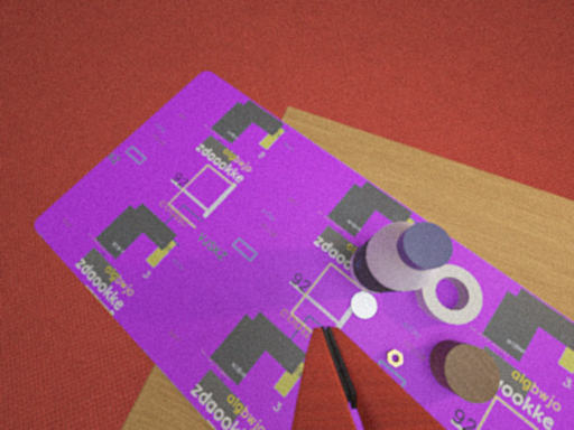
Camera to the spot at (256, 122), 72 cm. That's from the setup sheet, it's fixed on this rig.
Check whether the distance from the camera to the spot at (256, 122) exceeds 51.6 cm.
yes
